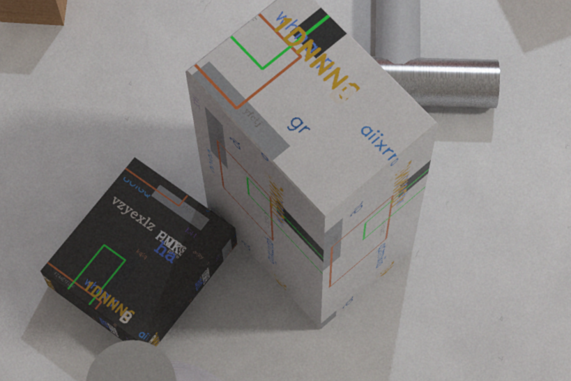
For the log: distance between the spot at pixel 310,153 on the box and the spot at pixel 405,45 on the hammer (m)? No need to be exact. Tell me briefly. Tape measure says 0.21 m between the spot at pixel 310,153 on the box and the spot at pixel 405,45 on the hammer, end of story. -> I'll go with the given 0.21 m.
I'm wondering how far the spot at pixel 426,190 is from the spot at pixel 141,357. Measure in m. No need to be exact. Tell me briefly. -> It comes to 0.38 m.
